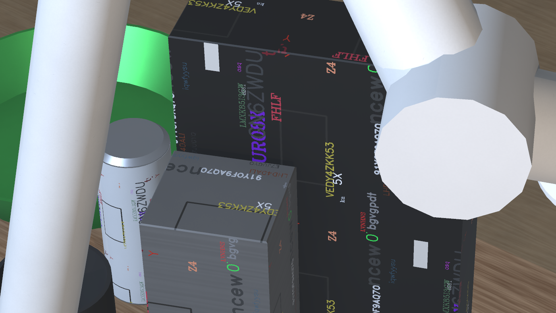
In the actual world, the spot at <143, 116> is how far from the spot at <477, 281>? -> 12.7 inches
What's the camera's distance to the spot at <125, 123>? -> 47.2 inches
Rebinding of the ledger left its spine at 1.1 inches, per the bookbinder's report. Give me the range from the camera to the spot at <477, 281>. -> 49.7 inches
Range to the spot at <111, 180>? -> 46.5 inches
